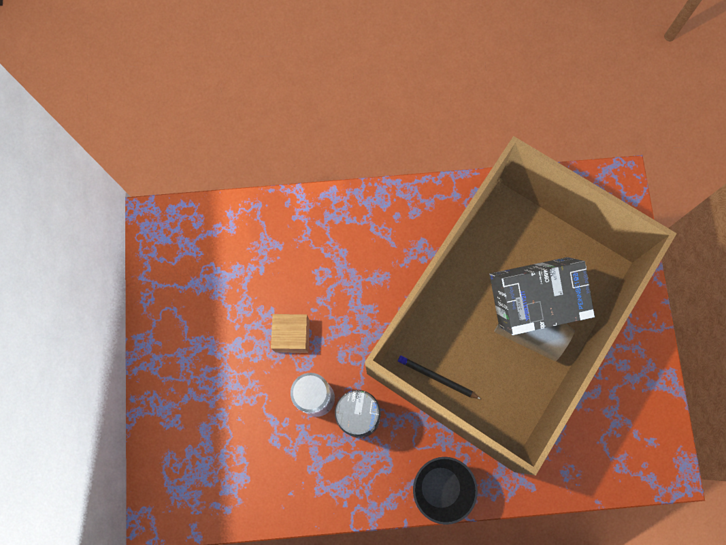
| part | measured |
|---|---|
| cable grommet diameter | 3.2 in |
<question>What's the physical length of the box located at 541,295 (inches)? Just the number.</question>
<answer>5.1</answer>
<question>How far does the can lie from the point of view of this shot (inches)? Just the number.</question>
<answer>42.3</answer>
